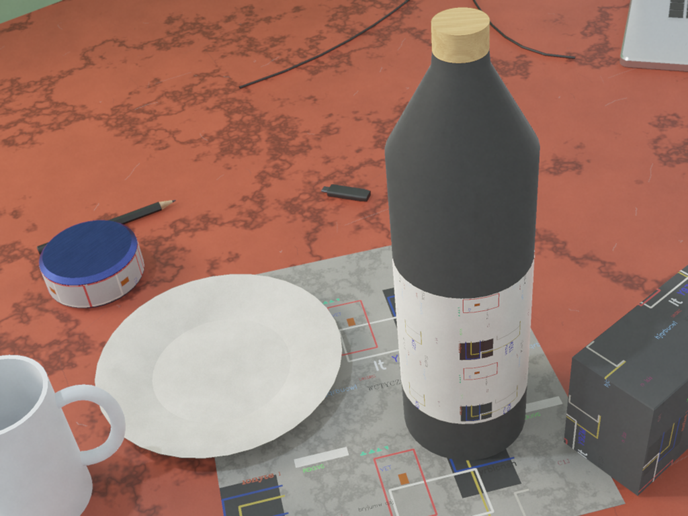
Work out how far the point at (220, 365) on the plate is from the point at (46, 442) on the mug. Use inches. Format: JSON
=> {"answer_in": 7}
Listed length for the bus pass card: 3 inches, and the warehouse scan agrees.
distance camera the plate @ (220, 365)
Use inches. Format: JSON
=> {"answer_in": 29}
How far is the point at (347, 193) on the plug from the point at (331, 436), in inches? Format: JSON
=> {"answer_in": 11}
